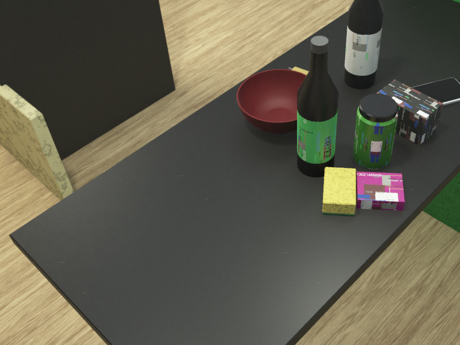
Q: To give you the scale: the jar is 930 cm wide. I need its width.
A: 930 cm can't be right. It looks like about 7.6 cm.
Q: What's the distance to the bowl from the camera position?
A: 132.3 cm.
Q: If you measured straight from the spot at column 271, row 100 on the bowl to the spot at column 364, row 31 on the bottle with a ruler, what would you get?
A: 25.6 cm.
